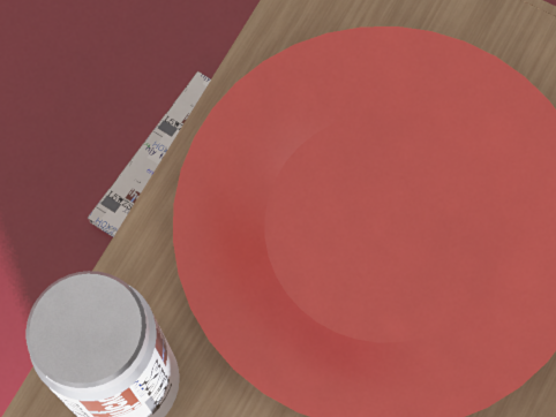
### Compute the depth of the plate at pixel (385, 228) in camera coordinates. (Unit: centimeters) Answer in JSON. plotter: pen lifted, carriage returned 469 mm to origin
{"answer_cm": 80.6}

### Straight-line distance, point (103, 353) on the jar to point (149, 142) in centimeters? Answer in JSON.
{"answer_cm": 72.8}

